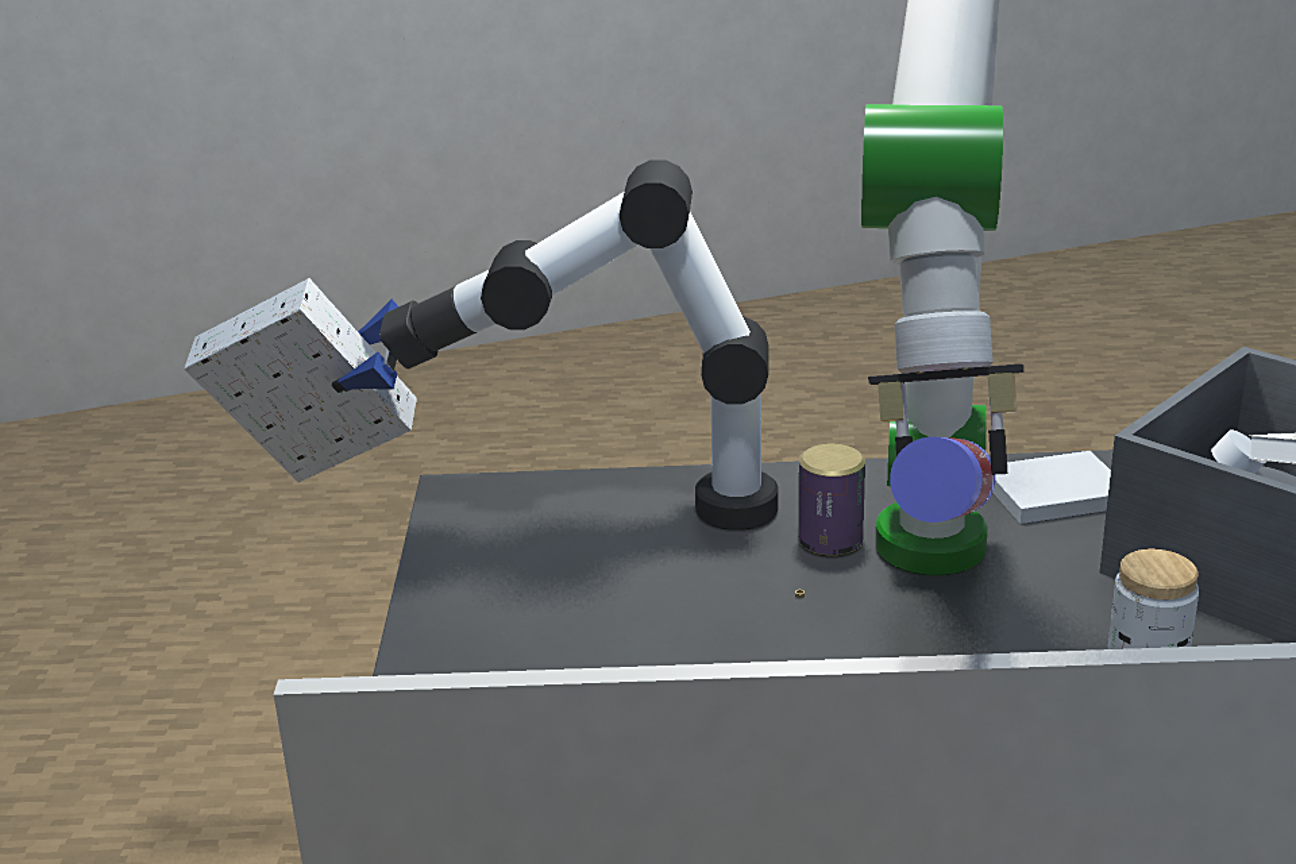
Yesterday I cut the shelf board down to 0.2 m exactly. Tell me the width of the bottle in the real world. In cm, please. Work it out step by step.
Depth ≈ 111.7 cm
Endpoints: (942, 438), (942, 520)
Apparent span = 520 - 438 = 82 px
Focal length ≈ 1600 px
Actual span = depth * apparent span / focal length = 111.7 * 82 / 1600 = 5.7 cm
